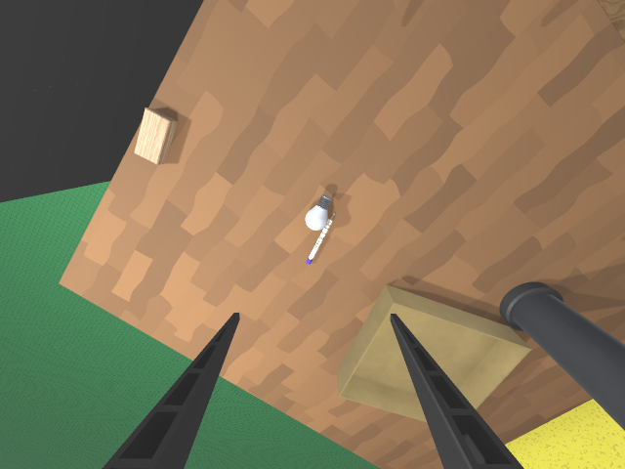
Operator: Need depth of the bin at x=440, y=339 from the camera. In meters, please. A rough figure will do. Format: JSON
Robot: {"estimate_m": 0.46}
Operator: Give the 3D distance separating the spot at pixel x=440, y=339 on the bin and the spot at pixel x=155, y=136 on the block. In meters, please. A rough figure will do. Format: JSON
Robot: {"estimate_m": 0.57}
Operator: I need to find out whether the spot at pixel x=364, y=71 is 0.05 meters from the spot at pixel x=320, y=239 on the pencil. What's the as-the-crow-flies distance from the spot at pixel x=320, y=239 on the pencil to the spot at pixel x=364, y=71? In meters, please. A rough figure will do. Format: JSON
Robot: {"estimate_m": 0.23}
